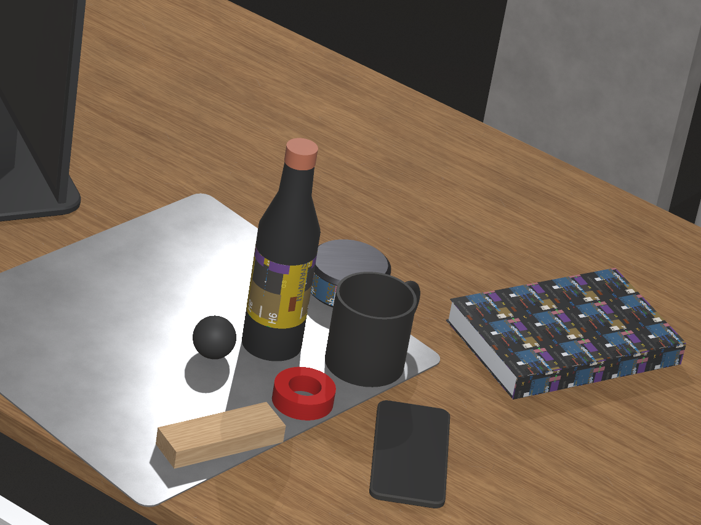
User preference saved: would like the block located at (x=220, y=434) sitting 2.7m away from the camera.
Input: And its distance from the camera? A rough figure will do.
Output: 2.5m
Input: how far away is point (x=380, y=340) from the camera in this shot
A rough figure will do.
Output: 2.6m
